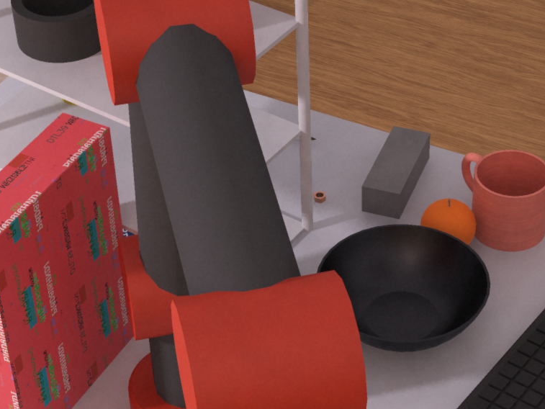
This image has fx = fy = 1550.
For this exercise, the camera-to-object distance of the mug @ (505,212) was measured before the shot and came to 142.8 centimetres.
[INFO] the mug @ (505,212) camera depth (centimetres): 142.8
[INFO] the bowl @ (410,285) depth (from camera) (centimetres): 141.9
